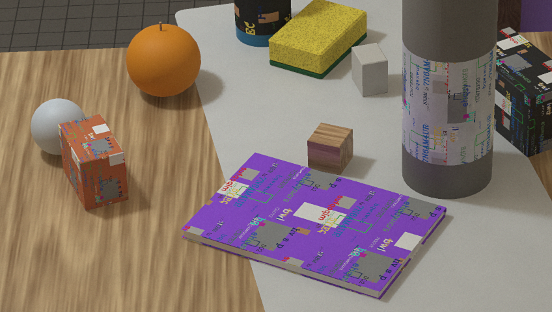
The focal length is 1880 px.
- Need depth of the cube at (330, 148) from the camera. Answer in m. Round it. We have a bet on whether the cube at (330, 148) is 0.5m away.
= 1.8
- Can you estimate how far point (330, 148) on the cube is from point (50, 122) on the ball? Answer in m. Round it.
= 0.3
